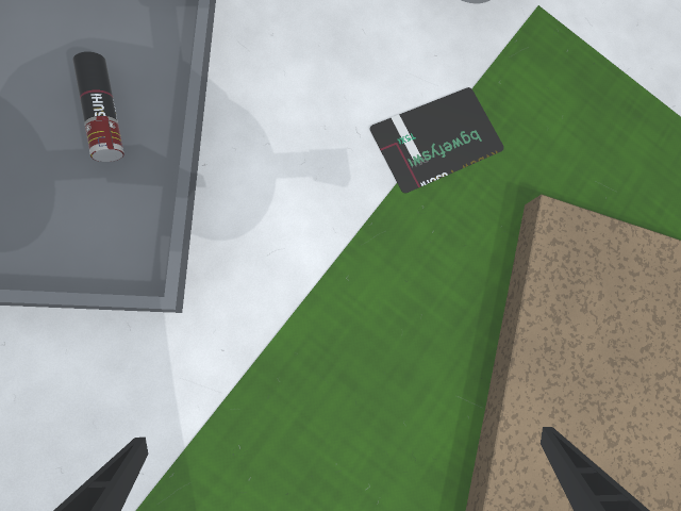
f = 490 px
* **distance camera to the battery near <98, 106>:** 11.7 inches
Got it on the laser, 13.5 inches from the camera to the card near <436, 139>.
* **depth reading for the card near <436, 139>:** 13.5 inches
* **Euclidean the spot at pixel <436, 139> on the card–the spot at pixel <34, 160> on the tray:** 10.1 inches
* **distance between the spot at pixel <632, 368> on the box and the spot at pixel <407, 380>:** 5.6 inches
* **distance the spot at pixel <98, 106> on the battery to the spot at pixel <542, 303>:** 11.7 inches
